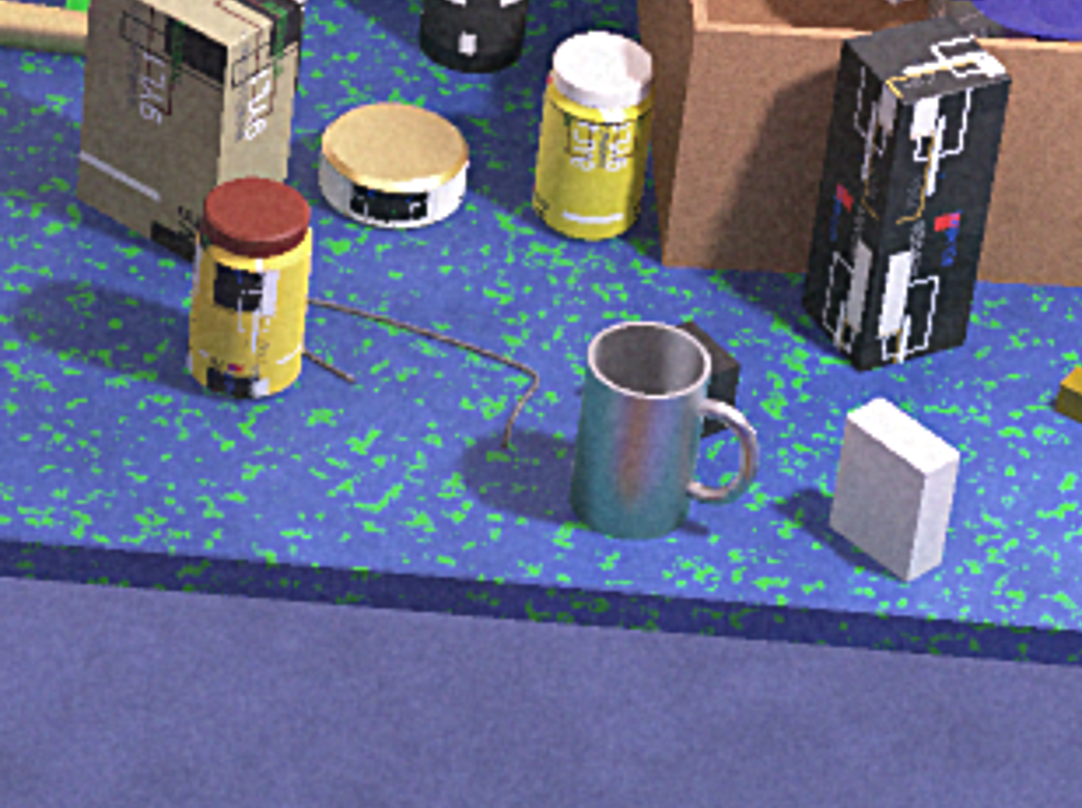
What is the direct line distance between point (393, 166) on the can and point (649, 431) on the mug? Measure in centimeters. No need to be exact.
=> 32cm
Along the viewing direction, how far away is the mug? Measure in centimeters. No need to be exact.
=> 307cm
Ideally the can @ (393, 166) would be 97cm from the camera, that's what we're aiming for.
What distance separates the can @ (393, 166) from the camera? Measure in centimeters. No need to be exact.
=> 329cm
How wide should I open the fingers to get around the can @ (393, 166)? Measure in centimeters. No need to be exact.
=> 8cm
